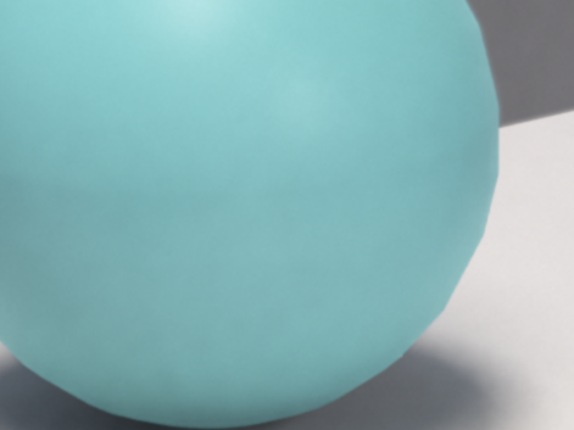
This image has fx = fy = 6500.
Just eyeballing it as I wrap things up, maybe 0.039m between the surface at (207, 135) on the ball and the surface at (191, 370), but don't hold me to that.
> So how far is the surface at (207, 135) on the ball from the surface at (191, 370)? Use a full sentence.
The surface at (207, 135) on the ball and the surface at (191, 370) are 0.03m apart.
